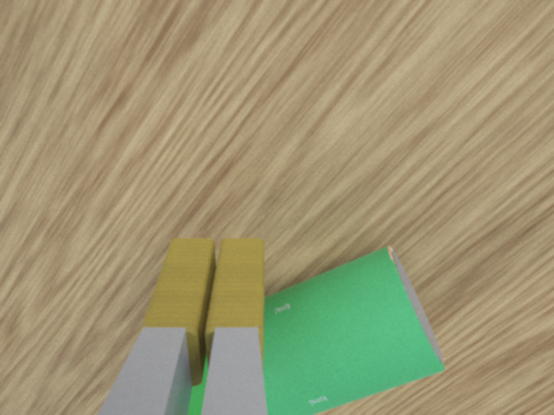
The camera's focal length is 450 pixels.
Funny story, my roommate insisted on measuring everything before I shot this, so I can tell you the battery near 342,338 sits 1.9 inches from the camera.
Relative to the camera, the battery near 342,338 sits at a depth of 1.9 inches.
